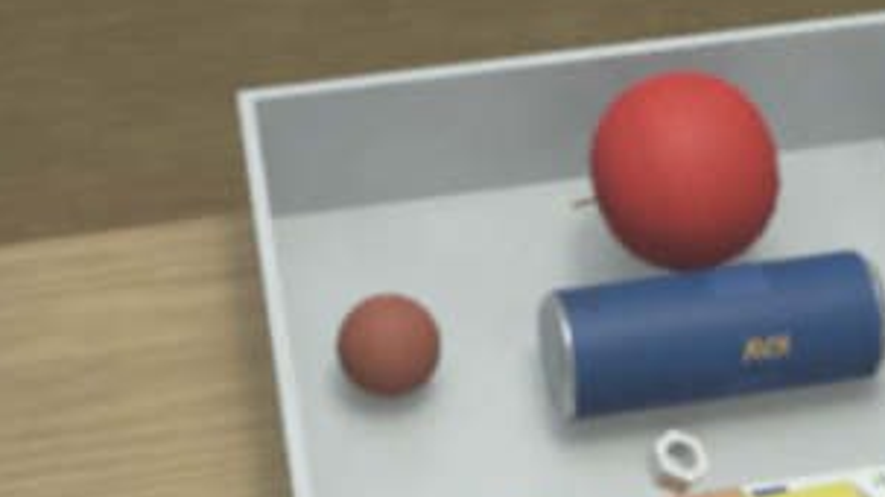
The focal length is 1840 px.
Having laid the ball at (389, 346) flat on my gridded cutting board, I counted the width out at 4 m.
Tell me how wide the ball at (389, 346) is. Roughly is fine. 4 m can't be right. It looks like about 4 centimeters.
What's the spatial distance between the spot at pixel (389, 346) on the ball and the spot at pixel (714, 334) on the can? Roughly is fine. 13 centimeters
